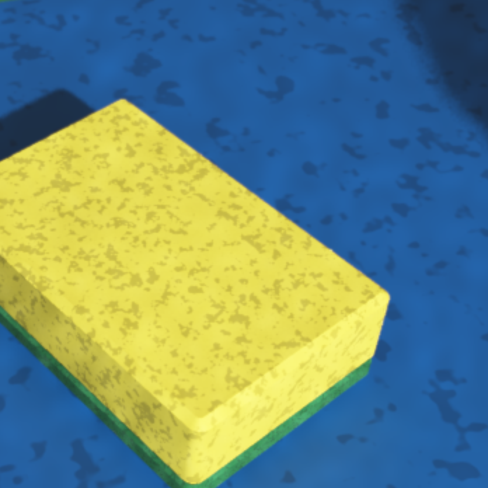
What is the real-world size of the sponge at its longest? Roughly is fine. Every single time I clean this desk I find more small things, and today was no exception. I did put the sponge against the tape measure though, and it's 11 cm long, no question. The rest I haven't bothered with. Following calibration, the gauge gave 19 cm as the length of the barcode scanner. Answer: 11 cm
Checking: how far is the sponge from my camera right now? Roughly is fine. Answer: 30 cm
